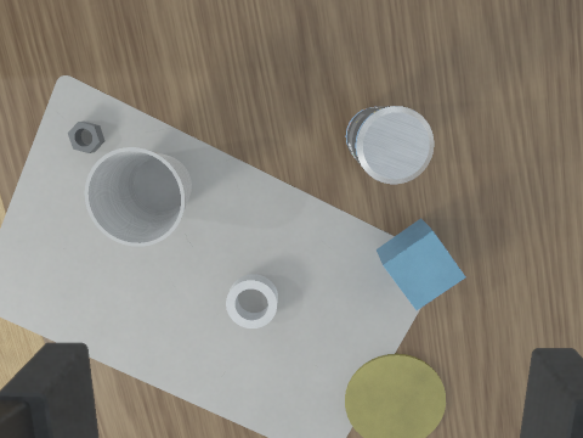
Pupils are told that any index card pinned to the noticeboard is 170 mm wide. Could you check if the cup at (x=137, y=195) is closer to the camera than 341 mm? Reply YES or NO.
NO

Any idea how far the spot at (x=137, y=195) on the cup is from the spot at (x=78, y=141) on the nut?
71 mm

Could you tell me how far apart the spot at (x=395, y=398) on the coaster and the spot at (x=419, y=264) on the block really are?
165 mm

